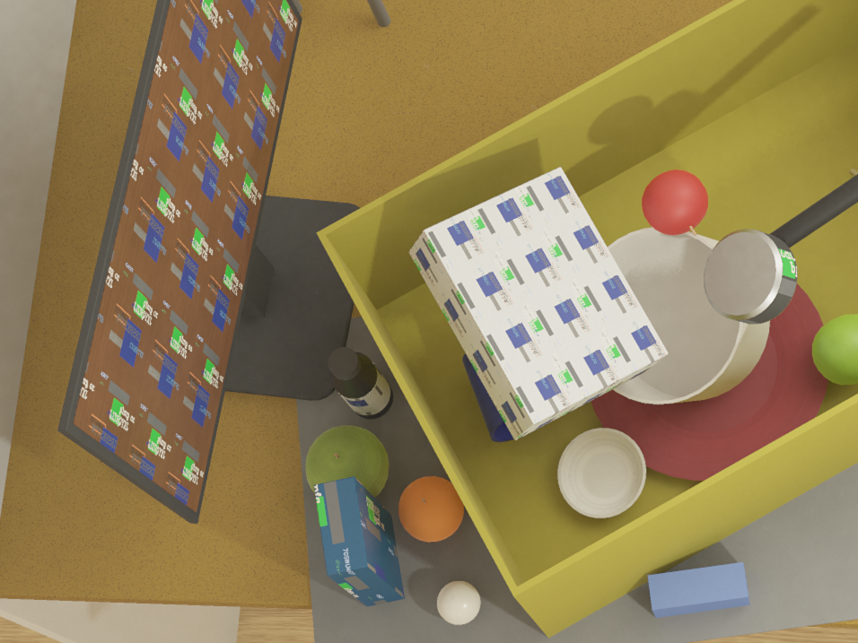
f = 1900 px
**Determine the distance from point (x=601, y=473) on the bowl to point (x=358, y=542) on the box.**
Around 0.28 m

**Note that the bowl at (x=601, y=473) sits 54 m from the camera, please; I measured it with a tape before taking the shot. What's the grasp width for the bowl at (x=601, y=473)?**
Around 0.09 m

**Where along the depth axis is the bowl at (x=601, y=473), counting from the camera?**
54 m can't be right. It looks like about 1.9 m.

